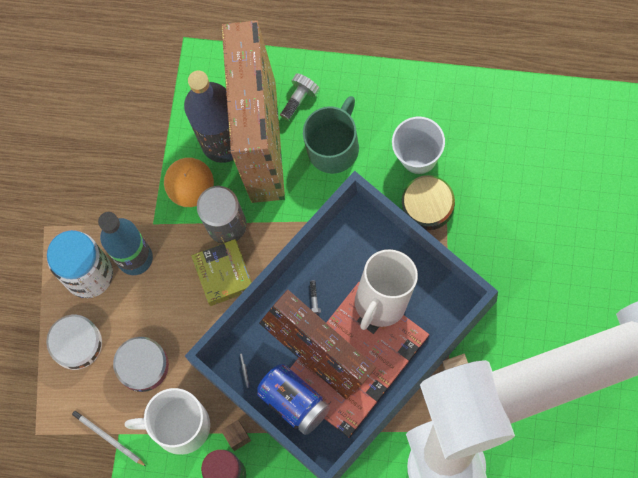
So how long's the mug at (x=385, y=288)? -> About 0.13 metres.
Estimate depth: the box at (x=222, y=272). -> About 2.84 metres.
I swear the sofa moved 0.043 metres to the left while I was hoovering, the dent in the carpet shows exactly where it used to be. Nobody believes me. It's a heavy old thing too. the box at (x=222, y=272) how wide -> About 0.08 metres.
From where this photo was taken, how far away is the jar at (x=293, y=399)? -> About 2.73 metres.
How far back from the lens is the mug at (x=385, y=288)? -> About 2.83 metres.
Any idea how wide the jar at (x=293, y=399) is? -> About 0.06 metres.
